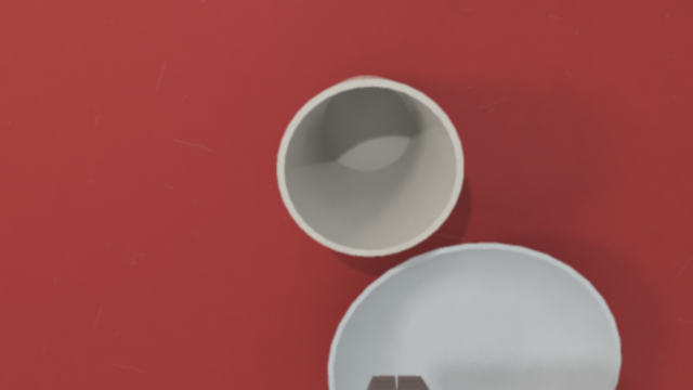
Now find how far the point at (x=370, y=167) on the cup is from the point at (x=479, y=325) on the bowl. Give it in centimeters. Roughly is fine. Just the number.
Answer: 12
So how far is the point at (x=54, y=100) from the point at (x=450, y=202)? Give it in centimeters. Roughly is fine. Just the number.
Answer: 22
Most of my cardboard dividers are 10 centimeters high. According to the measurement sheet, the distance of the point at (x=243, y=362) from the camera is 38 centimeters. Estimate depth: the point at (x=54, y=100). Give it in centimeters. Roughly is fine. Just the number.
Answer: 32
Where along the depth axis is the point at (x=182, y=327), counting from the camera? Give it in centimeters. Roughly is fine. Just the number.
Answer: 37
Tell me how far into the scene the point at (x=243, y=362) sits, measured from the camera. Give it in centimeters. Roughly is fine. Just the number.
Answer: 38
